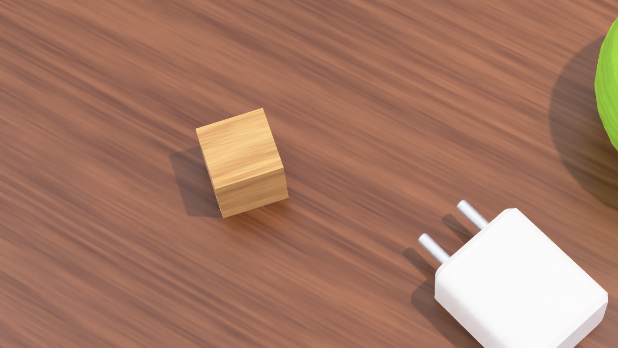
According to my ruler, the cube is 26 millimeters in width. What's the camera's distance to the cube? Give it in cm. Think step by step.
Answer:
Actual size = 2.6 cm (from the question)
Edges: (208, 173), (277, 151)
Size in the image = sqrt((277 - 208)^2 + (173 - 151)^2) = 72 px
Focal length ≈ 1550 px
Distance = focal length * actual size / size in the image = 1550 * 2.6 / 72 = 56.0 cm
